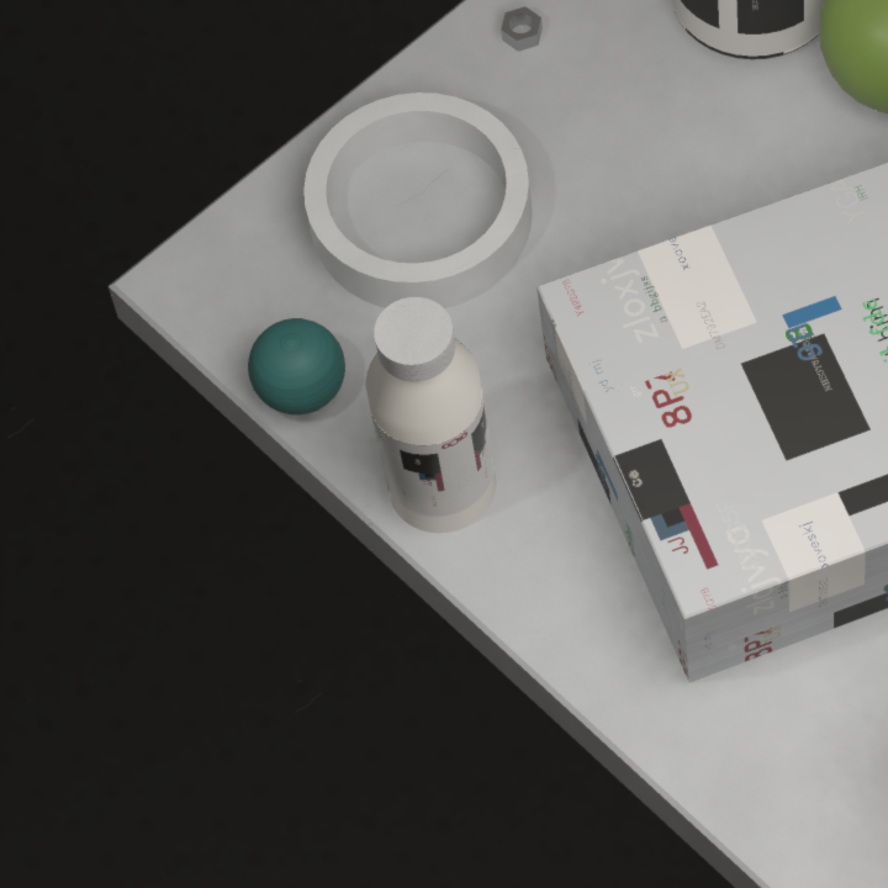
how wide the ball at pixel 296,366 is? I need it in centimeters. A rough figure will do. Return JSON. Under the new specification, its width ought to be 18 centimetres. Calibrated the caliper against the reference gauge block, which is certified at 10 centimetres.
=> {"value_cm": 4}
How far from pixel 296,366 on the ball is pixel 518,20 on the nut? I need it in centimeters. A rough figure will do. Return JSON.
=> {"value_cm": 21}
